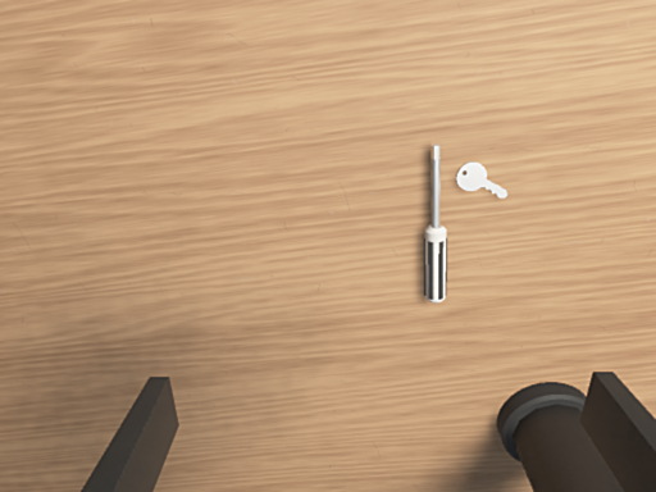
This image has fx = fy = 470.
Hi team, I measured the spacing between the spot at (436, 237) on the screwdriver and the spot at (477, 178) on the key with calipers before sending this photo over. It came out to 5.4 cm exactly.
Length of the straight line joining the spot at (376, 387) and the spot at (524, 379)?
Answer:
13.7 cm
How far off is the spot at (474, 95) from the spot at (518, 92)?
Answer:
3.1 cm
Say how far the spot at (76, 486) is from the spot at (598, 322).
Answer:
55.4 cm
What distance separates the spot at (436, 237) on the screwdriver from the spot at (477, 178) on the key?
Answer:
5.4 cm
